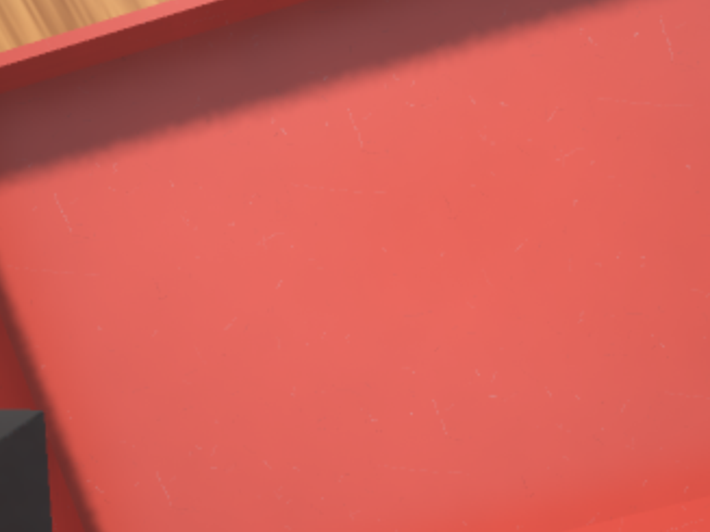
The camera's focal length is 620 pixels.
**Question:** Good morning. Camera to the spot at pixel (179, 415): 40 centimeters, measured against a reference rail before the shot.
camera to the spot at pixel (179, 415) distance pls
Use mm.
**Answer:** 400mm.

